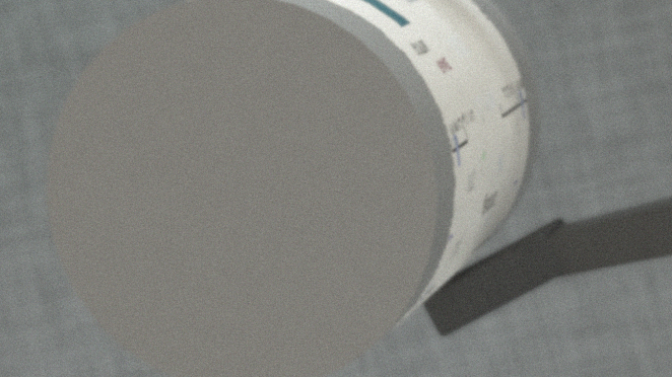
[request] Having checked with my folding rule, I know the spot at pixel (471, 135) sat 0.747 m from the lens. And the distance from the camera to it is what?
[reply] 0.747 m.
